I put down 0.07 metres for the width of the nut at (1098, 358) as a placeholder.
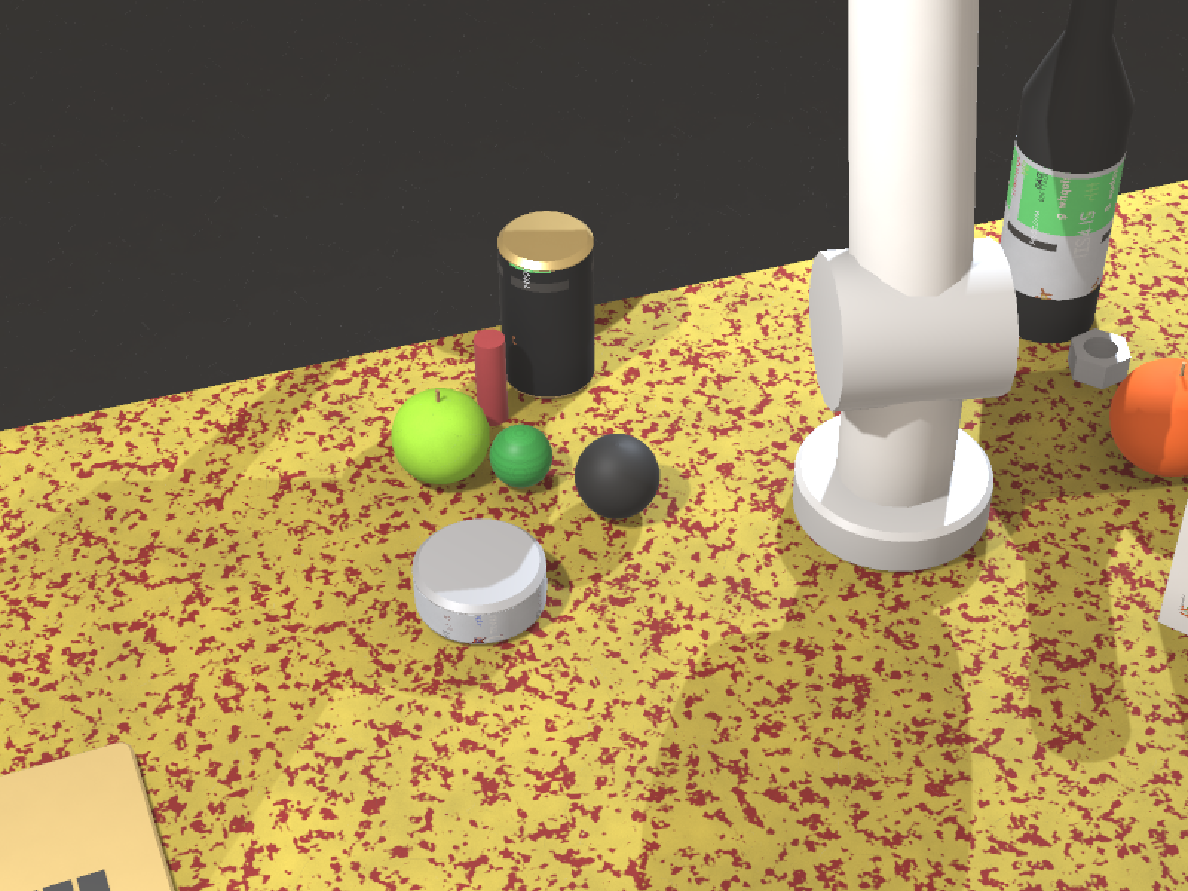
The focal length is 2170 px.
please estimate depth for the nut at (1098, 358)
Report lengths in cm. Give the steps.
Real size ~ 4.1 cm
Edge pixels: (1070, 353), (1128, 364)
Apparent size = sqrt((1128 - 1070)**2 + (364 - 353)**2) = 59 px
Distance = focal length * real size / apparent size = 2170 * 4.1 / 59 = 150.8 cm
